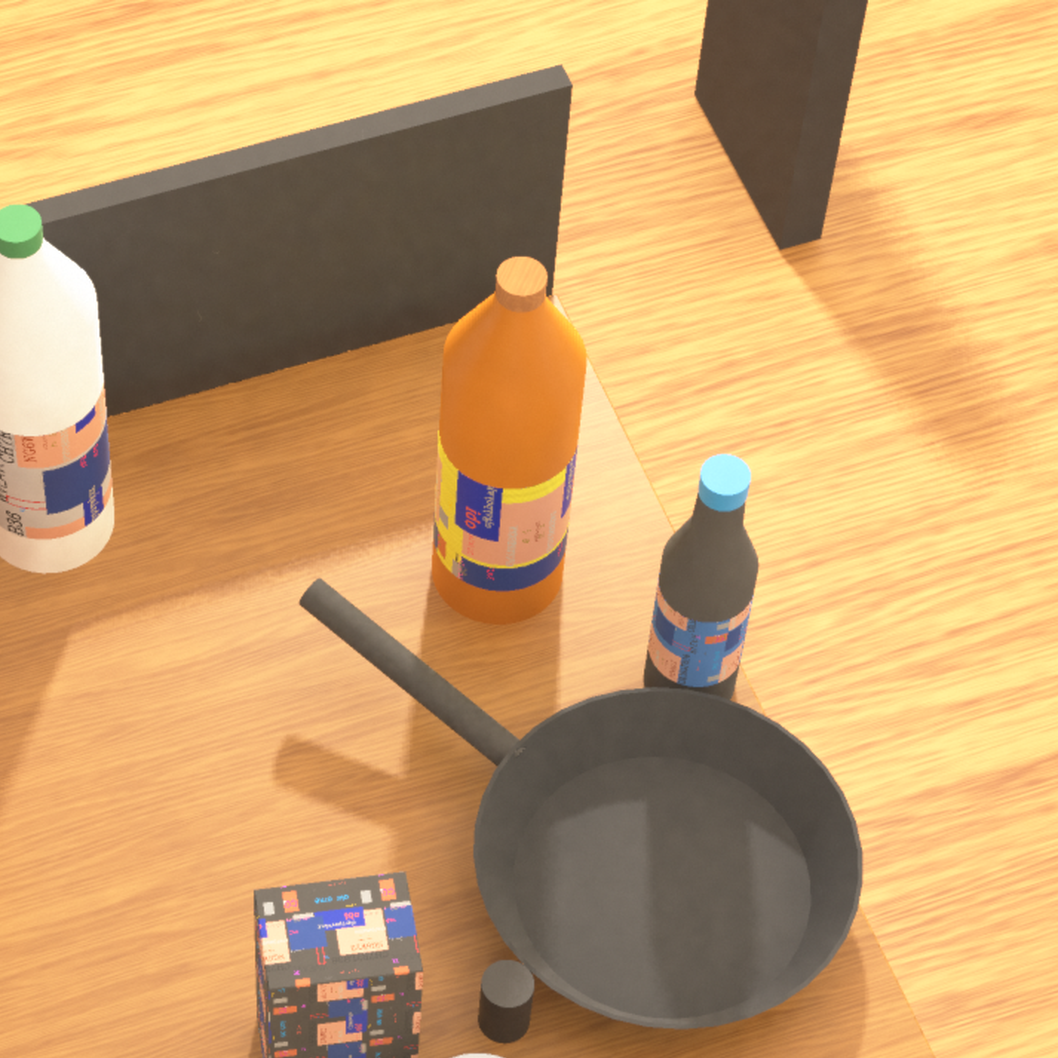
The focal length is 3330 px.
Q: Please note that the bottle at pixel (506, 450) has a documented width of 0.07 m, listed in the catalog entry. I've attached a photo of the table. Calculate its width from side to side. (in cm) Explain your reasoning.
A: Physical size ≈ 7.0 cm (as stated)
No estimate is needed, so the answer is 7.0 cm.
